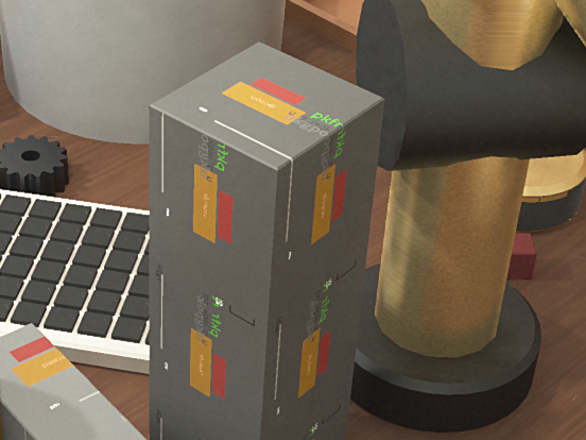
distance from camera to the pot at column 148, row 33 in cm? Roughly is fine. It's 93 centimeters away.
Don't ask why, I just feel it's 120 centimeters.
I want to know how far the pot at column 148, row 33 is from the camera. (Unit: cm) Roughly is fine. It's about 93 centimeters away.
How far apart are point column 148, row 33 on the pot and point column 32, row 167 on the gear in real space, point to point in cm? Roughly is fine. It's about 11 centimeters.
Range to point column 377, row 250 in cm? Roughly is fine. I'd estimate 91 centimeters.
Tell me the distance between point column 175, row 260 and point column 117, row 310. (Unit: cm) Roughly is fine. It's about 17 centimeters.
